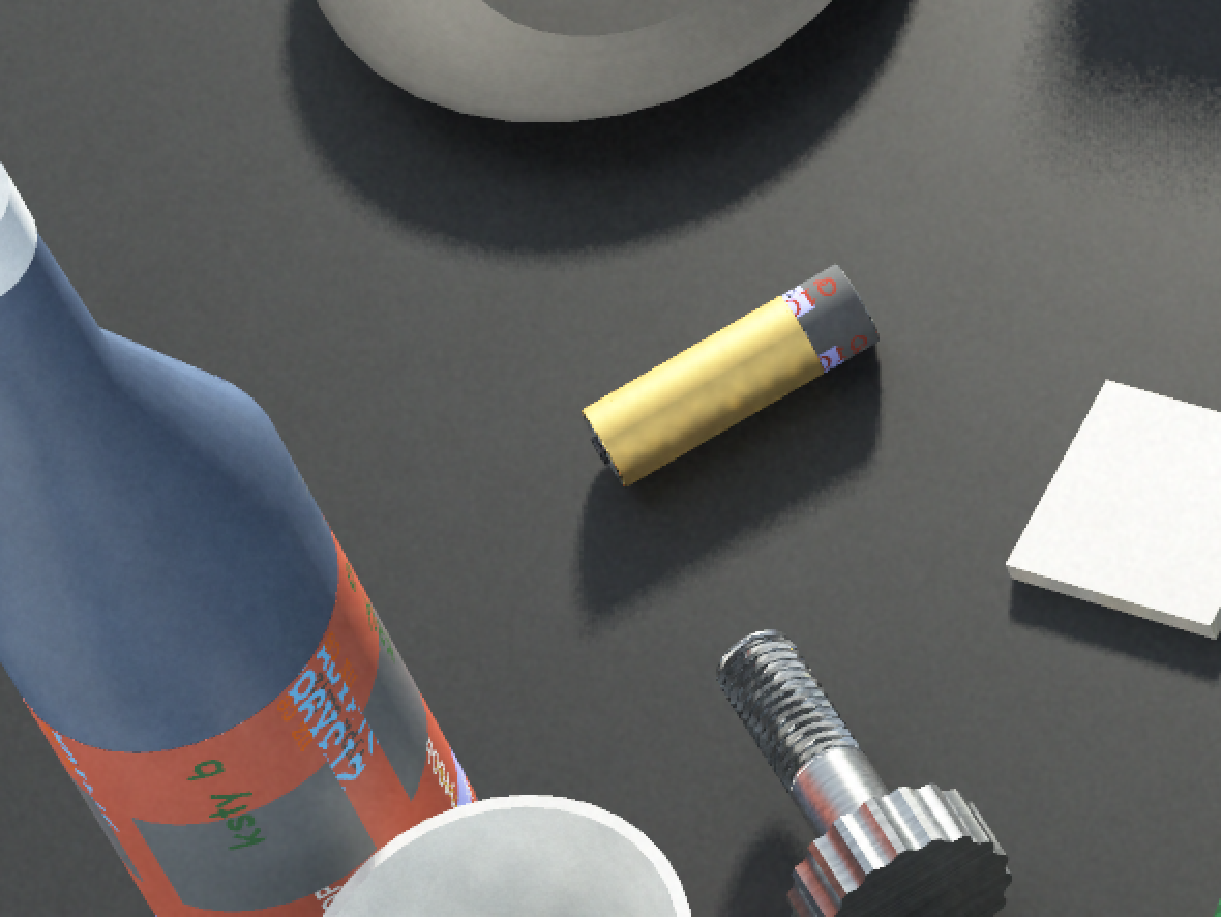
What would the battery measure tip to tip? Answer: approx. 0.07 m
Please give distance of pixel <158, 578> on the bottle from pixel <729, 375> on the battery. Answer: approx. 0.25 m
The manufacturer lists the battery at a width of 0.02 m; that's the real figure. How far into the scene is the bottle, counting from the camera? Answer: approx. 1.79 m
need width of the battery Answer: 0.02 m
